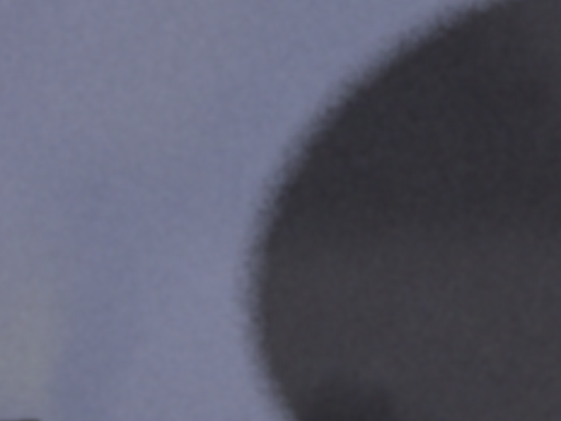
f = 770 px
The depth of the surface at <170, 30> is 7 cm.
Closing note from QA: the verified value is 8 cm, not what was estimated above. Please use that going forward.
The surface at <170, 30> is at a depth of 8 cm.
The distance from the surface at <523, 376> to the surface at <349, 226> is 3 cm.
